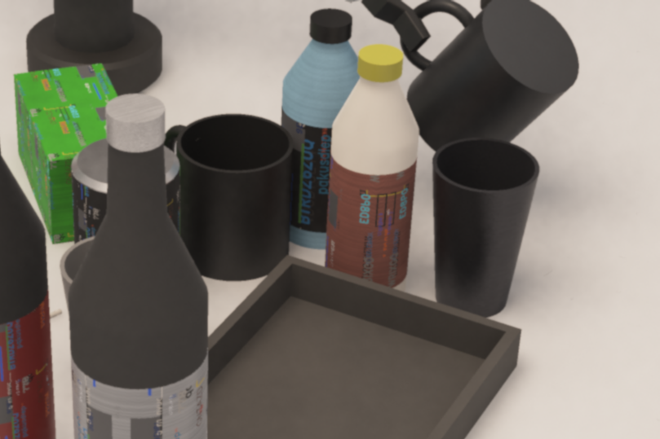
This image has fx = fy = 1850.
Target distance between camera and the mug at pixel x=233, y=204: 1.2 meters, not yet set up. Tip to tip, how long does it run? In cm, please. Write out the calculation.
Distance ~ 134.9 cm
Edges: (223, 114), (252, 279)
Size in the image = sqrt((252 - 223)**2 + (279 - 114)**2) = 168 px
Physical size = distance * size in the image / focal length = 134.9 * 168 / 1850 = 12.3 cm
